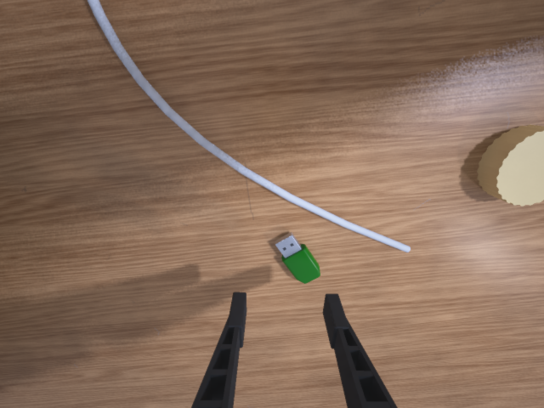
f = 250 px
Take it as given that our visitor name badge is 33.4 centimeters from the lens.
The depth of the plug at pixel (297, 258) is 15.5 centimeters.
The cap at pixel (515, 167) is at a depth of 12.8 centimeters.
